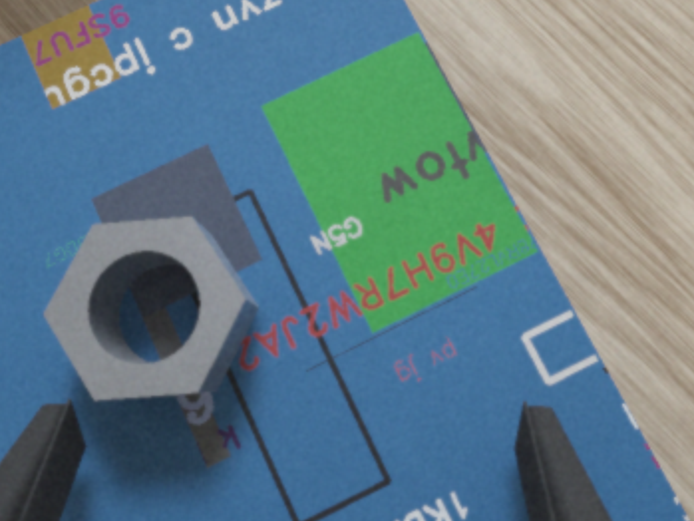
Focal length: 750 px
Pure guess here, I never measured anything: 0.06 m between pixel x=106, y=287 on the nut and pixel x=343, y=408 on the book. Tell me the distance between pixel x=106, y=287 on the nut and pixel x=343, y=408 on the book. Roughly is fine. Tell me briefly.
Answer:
I'd say 0.05 m.
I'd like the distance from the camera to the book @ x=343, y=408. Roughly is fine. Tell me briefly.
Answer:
It's 0.15 m away.
